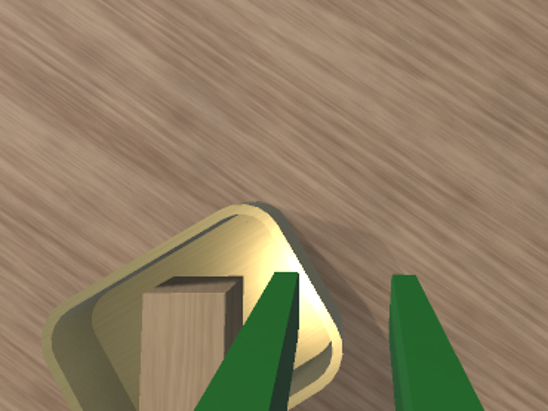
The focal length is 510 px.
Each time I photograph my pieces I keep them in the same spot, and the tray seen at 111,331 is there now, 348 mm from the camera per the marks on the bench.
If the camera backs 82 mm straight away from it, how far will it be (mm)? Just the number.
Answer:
430
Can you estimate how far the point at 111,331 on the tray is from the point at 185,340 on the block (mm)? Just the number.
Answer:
78
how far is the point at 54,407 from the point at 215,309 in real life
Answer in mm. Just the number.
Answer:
139
